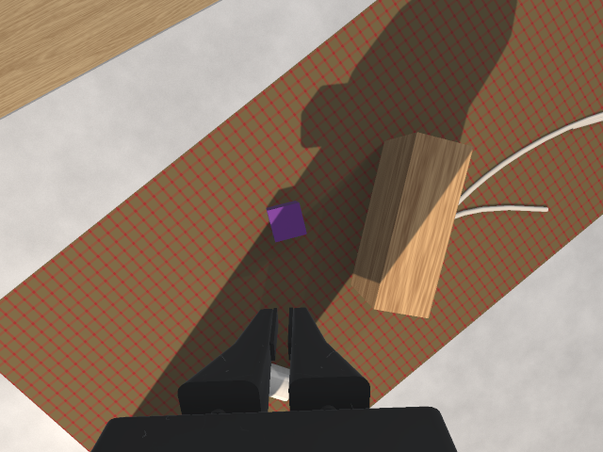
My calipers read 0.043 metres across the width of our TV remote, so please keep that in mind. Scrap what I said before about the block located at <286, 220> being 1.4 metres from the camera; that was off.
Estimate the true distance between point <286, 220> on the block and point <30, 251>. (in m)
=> That's roughly 0.206 metres.
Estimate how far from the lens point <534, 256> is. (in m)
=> 0.347 metres or so.
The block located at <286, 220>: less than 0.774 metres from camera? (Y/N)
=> Y.
